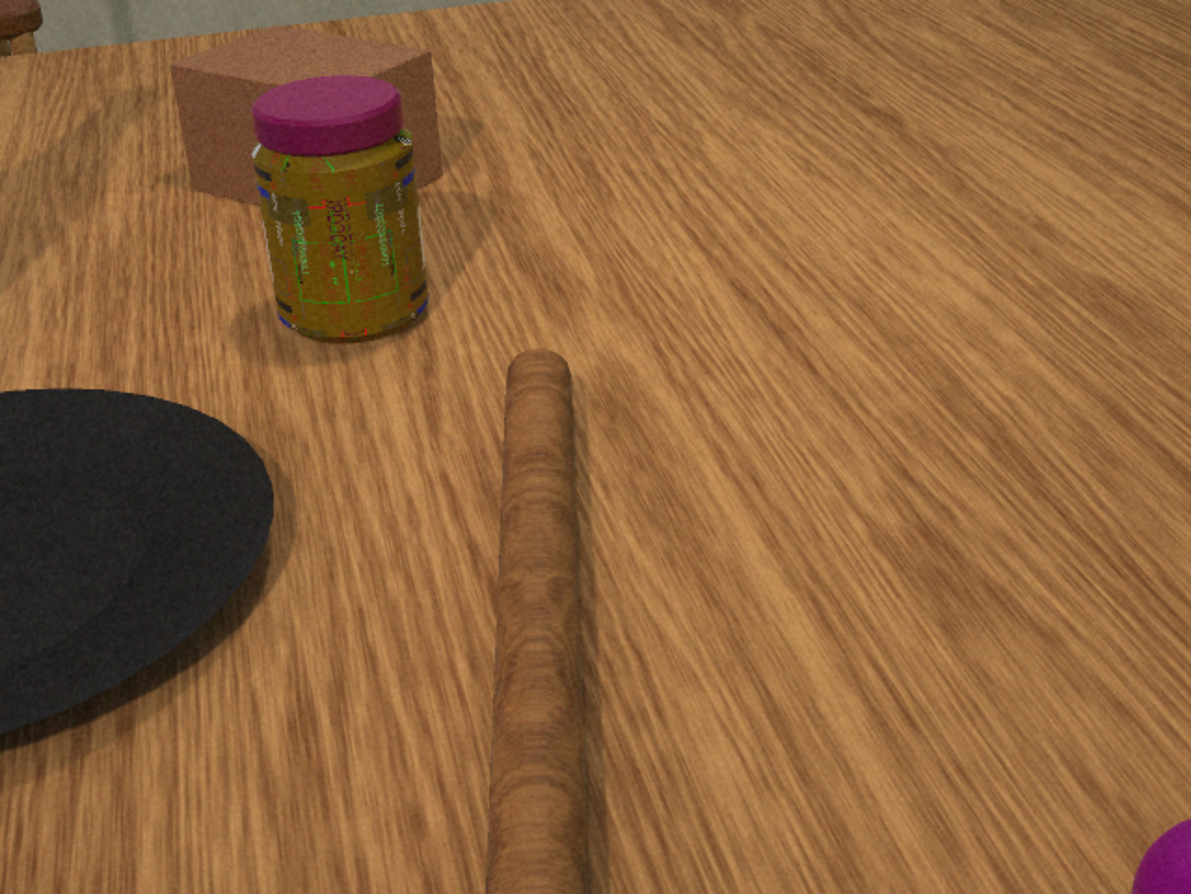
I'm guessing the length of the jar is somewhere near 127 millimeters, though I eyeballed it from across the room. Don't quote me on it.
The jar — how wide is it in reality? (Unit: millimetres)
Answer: about 64 millimeters
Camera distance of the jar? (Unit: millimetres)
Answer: about 622 millimeters
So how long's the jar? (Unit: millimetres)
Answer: about 110 millimeters
